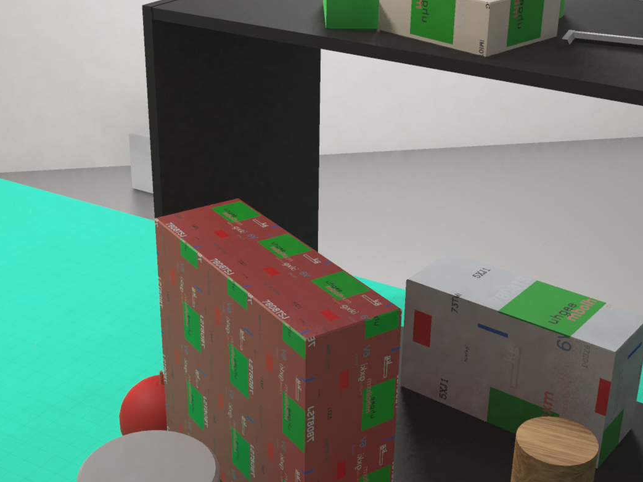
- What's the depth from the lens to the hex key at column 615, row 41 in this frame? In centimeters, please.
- 57.9 centimetres.
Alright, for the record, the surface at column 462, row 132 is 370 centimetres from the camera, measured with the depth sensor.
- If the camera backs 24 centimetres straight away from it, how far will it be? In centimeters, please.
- 394 centimetres.
